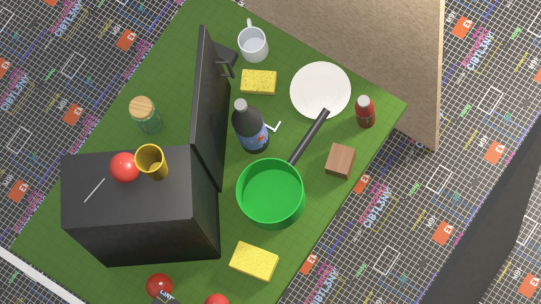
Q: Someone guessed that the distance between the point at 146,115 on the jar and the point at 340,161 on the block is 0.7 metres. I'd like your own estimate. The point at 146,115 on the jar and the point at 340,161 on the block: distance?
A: 0.5 metres
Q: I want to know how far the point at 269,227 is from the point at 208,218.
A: 0.21 metres
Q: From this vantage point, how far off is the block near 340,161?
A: 3.39 metres
